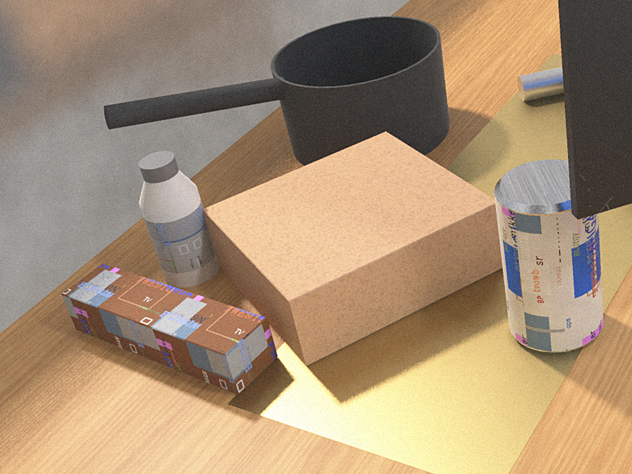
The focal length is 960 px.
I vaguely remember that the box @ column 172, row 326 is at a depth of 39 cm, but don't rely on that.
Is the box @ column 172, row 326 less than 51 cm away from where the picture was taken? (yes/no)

No.

